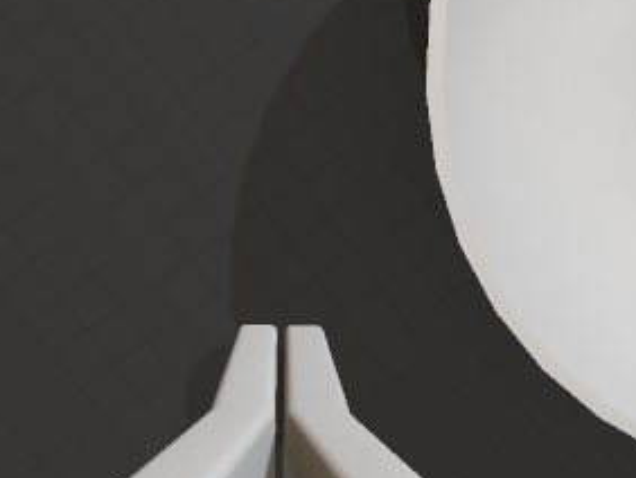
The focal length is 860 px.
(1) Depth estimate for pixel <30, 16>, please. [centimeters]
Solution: 19.4 centimeters.
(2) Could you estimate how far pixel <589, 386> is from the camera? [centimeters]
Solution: 18.1 centimeters.
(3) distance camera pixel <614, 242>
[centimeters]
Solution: 20.2 centimeters.
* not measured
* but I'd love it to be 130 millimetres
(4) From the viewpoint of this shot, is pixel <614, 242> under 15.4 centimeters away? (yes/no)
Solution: No.
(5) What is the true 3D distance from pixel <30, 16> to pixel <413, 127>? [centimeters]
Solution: 9.4 centimeters.
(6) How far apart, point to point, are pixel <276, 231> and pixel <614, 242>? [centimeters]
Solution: 7.8 centimeters.
